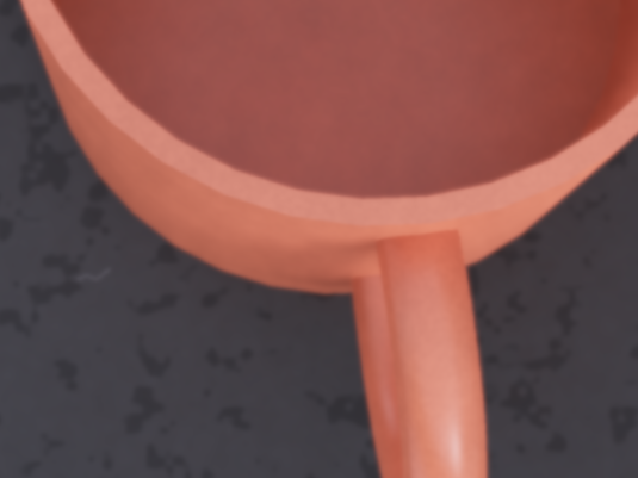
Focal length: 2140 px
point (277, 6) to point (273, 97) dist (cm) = 1.4
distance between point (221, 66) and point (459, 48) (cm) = 3.5
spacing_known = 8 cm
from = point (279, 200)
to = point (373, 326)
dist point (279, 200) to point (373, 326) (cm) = 8
